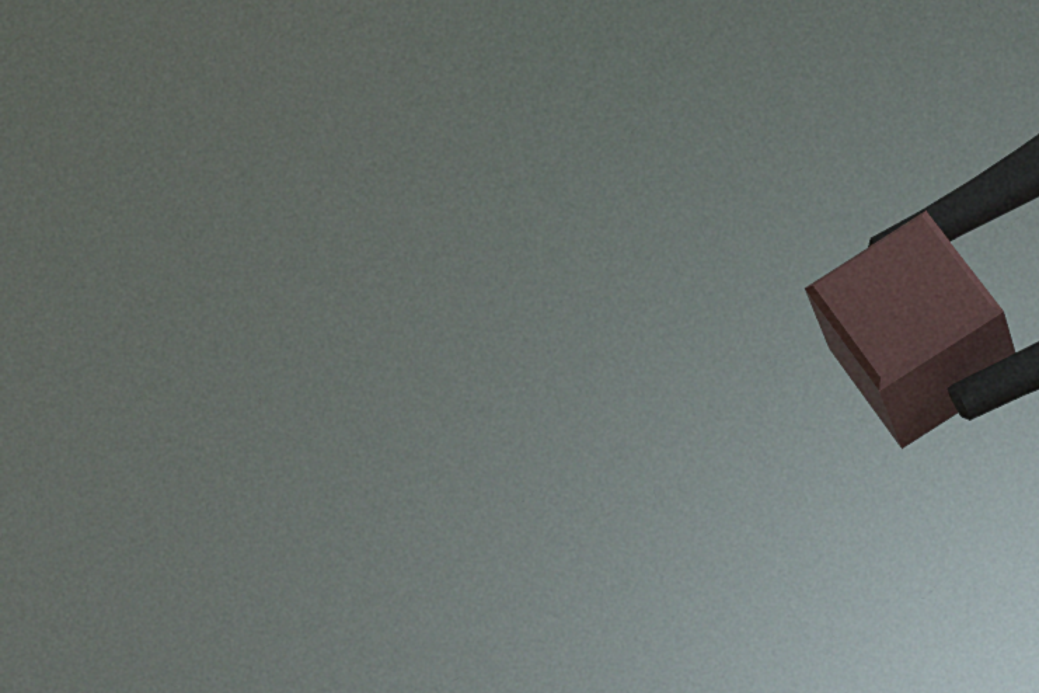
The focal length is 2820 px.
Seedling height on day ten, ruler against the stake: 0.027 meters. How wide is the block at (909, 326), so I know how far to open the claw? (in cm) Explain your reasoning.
Distance ≈ 47.5 cm
Edges: (849, 374), (979, 279)
Size in the image = √((979 − 849)² + (374 − 279)²) = 161 px
Real size = distance × size in the image / focal length = 47.5 × 161 / 2820 = 2.7 cm
